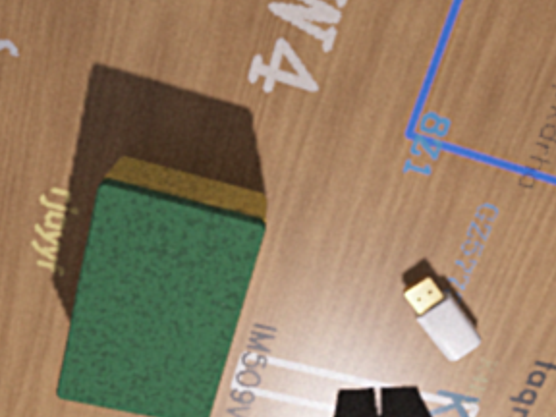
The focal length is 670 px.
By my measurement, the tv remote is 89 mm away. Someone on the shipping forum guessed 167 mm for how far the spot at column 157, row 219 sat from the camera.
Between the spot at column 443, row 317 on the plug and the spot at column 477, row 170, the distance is 61 mm.
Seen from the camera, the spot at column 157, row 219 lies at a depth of 226 mm.
